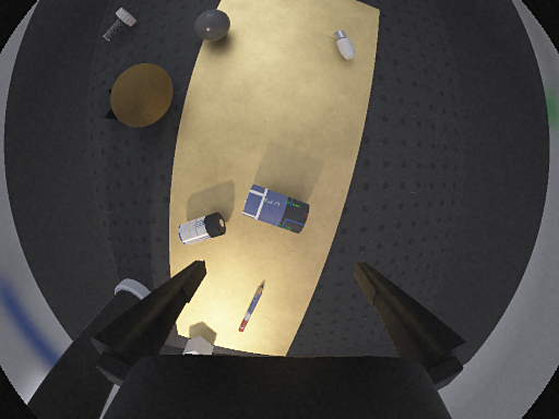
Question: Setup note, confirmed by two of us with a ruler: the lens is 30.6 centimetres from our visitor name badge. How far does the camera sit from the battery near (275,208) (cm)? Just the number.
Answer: 18.7

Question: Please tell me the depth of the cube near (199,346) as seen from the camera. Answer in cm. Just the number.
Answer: 26.5

